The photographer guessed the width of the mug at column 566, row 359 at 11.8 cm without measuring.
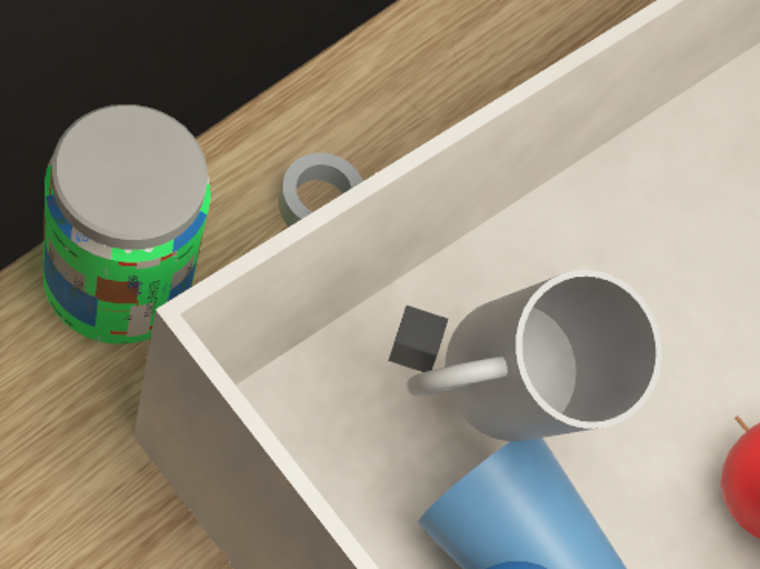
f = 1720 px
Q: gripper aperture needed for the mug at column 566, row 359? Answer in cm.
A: 7.2 cm
